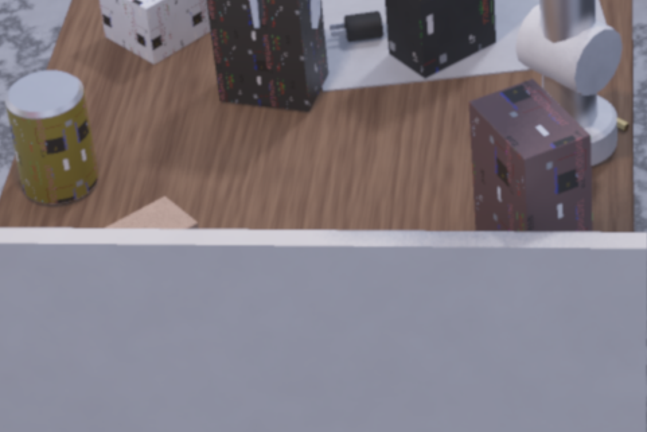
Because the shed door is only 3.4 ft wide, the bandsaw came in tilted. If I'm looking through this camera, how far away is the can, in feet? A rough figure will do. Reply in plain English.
In camera coordinates, the can has a depth of 7 ft.

